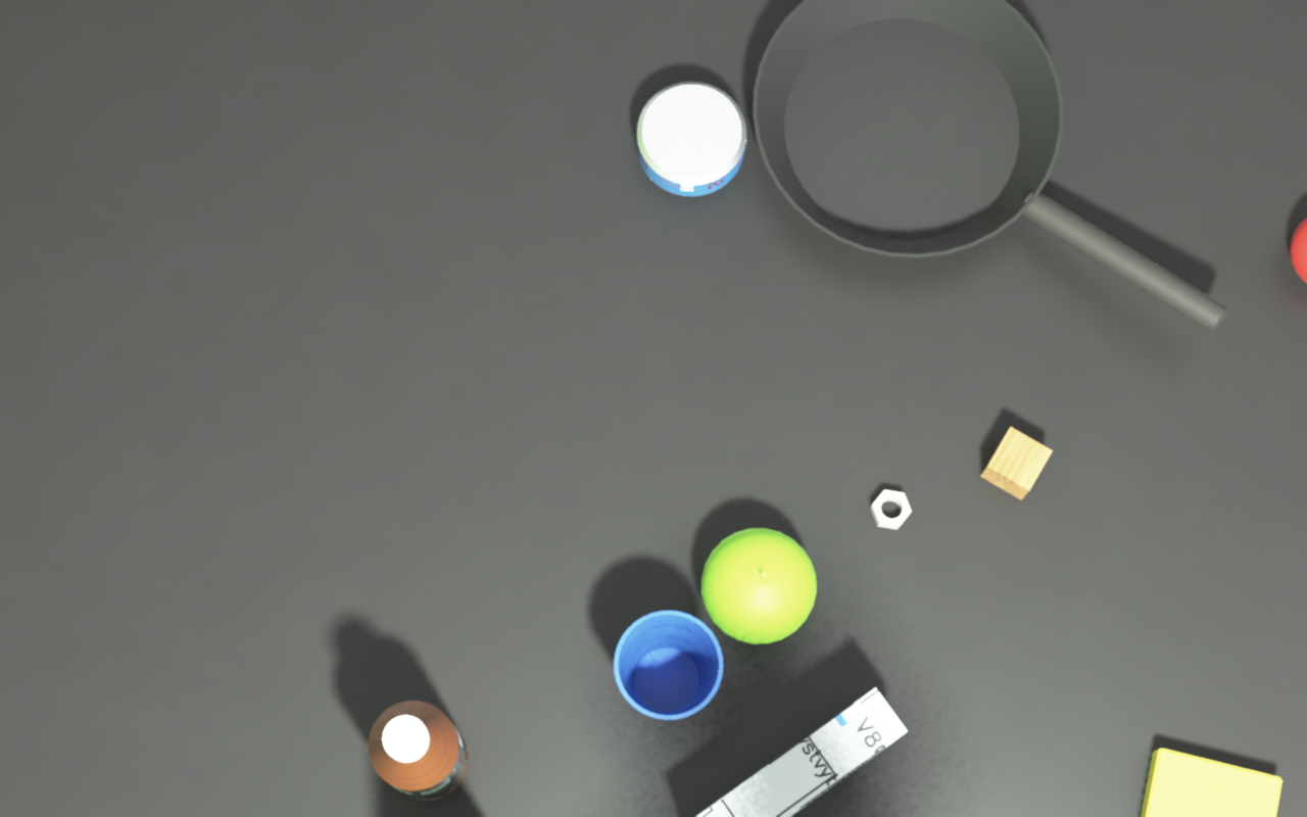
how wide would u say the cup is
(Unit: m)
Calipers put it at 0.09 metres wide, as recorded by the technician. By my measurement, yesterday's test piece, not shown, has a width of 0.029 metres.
0.09 m

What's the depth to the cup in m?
1.93 m

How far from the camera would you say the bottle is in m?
1.72 m

